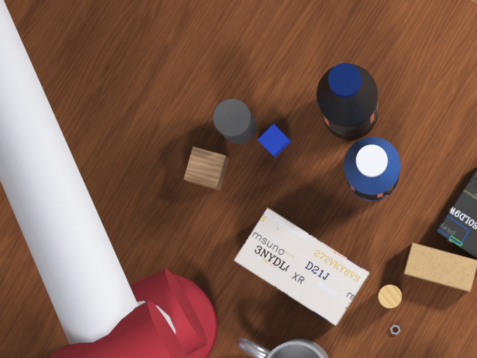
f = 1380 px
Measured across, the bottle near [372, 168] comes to 6 cm.
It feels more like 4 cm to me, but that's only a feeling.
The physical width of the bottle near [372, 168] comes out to 6 cm.
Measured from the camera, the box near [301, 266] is 140 cm away.
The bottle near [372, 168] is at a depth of 132 cm.
